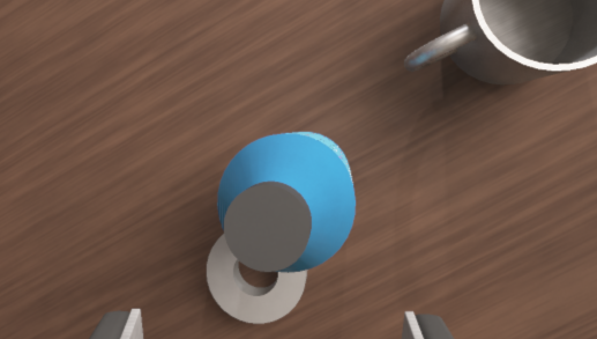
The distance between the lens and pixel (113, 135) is 37.8cm.
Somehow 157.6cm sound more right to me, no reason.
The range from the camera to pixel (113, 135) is 37.8cm.
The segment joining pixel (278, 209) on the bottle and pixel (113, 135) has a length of 24.6cm.
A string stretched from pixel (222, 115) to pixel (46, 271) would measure 18.6cm.
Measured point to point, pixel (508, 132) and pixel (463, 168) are 3.8cm apart.
